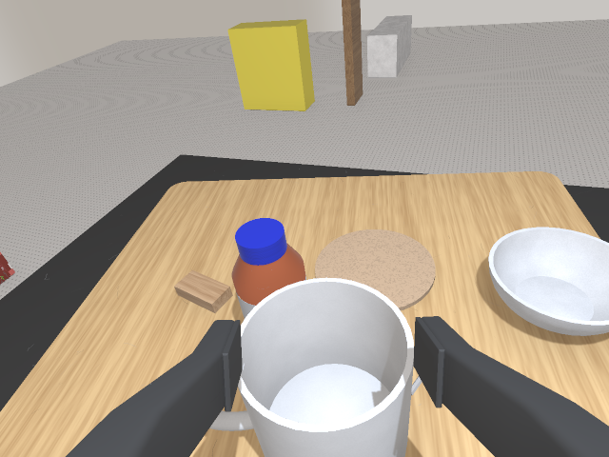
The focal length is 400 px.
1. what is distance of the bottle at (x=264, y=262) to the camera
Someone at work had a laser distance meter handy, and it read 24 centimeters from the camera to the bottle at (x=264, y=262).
The stated value is 24 centimeters.
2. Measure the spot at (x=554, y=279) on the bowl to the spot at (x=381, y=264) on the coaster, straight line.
Straight line: 13.2 centimeters.
